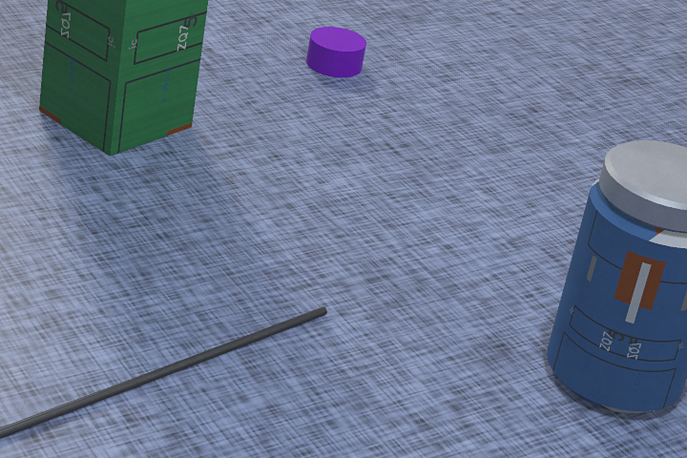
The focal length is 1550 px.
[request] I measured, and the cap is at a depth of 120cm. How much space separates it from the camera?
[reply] 120cm.
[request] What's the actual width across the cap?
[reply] 4.4cm.
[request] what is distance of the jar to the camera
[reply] 82.8cm.
